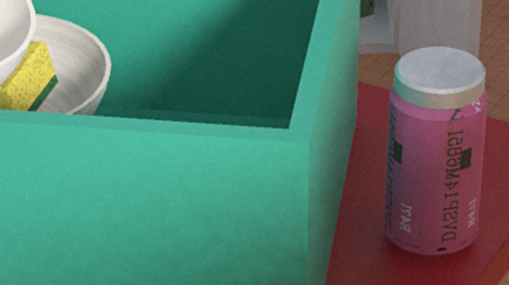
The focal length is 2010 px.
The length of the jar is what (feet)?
0.4 ft
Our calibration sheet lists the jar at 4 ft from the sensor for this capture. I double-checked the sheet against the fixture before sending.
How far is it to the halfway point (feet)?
2 ft
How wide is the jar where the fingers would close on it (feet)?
0.2 ft
